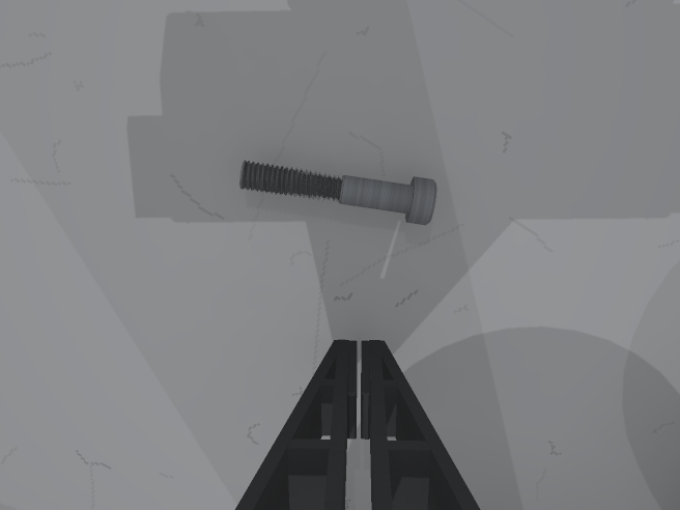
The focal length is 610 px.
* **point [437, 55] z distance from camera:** 0.12 metres.
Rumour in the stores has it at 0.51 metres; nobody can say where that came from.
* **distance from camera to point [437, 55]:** 0.12 metres.
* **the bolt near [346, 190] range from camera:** 0.12 metres.
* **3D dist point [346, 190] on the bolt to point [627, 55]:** 0.06 metres.
